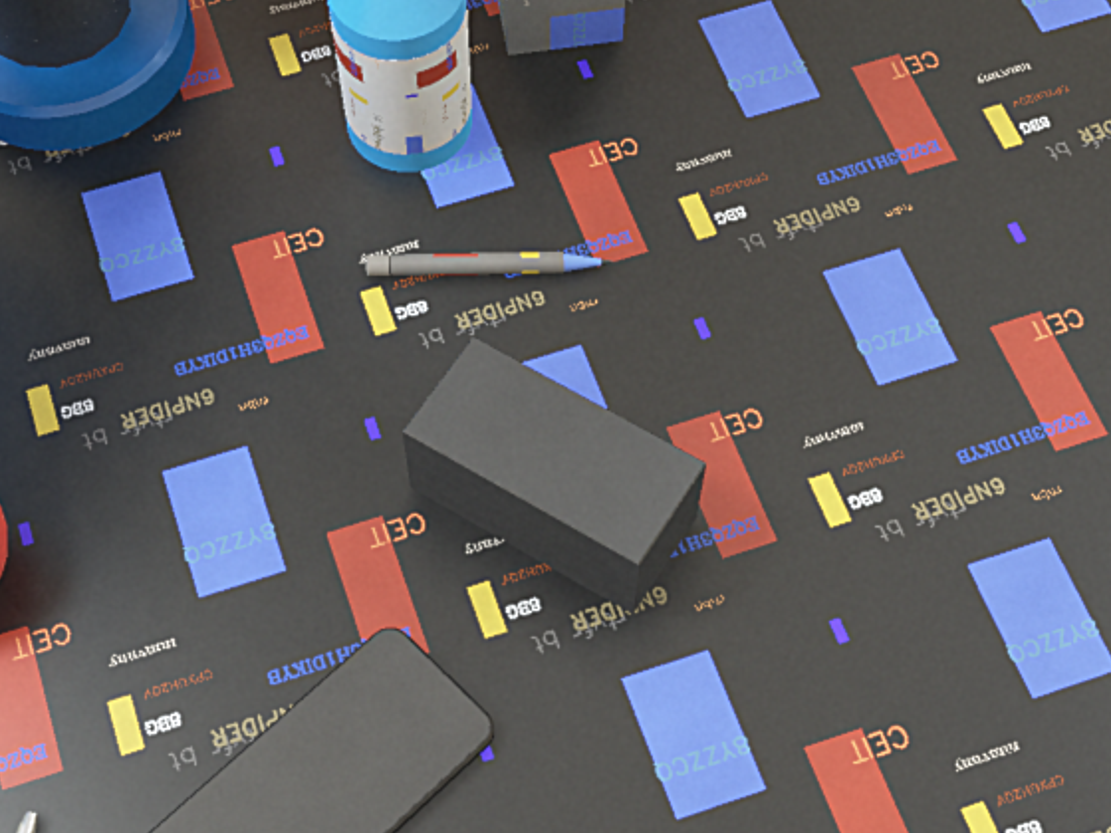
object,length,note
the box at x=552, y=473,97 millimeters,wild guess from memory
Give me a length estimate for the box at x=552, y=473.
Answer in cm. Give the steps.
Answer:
Depth: about 80.6 cm
Endpoints: (427, 400), (677, 543)
Apparent size = sqrt((677 - 427)^2 + (543 - 400)^2) = 288 px
Focal length: about 1780 px
Actual size = depth * apparent size / focal length = 80.6 * 288 / 1780 = 13.0 cm
